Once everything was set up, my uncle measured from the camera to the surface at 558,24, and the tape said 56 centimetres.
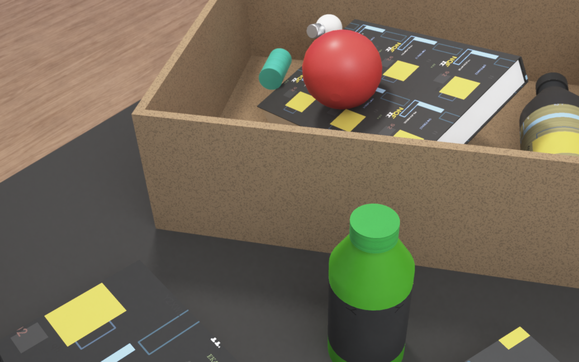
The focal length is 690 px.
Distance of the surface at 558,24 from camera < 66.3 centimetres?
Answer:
Yep.
